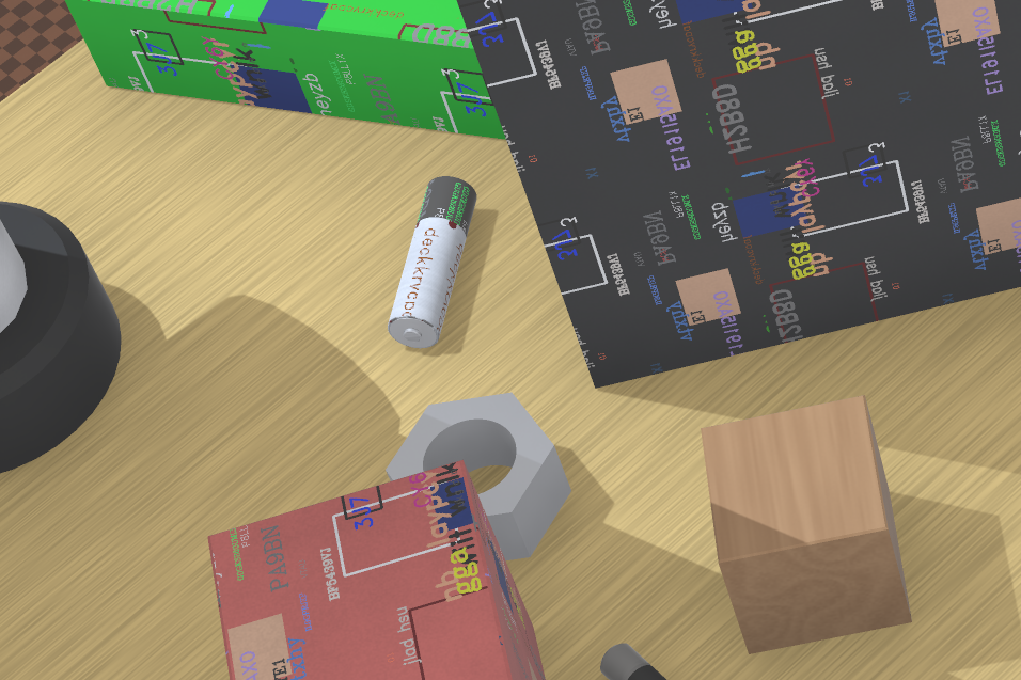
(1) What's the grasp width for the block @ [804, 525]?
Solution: It's about 4.3 cm across.
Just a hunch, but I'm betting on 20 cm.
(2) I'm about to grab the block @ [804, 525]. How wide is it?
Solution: Just about 4.3 cm.
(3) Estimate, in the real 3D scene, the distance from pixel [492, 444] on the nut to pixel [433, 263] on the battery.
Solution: Just about 6.4 cm.
